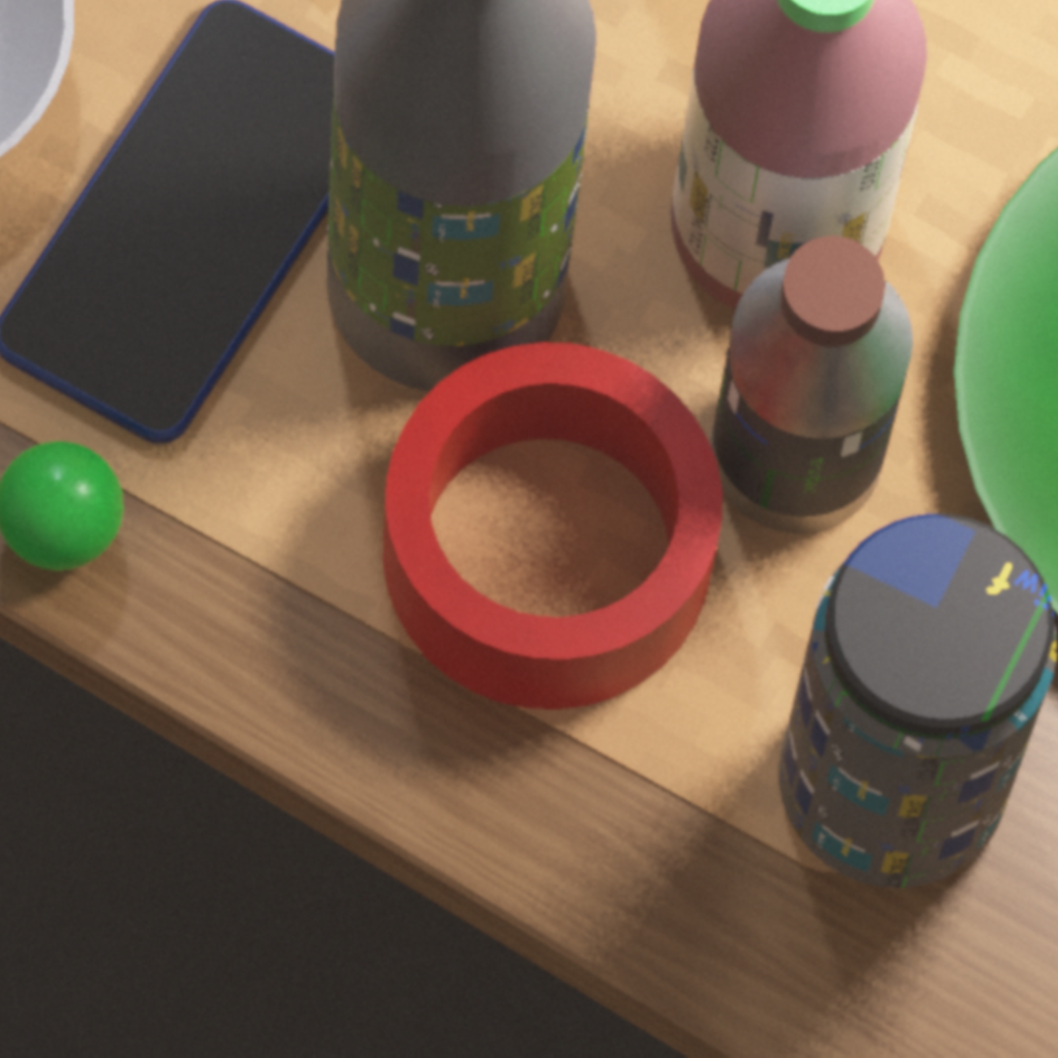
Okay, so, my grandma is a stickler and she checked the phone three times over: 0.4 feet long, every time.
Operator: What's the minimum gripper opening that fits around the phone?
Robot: 0.2 feet
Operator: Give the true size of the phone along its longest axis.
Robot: 0.4 feet
